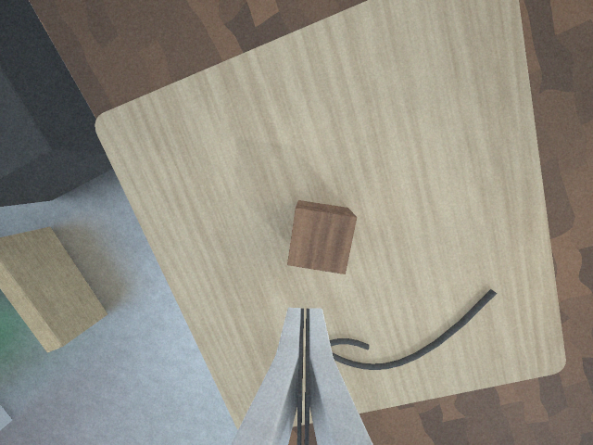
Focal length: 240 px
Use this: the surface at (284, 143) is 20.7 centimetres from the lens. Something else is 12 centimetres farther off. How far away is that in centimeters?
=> 32.7 centimetres
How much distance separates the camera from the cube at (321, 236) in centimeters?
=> approximately 17.6 centimetres
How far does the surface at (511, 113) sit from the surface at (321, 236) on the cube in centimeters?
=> approximately 18.3 centimetres
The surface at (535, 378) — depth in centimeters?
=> approximately 24.2 centimetres
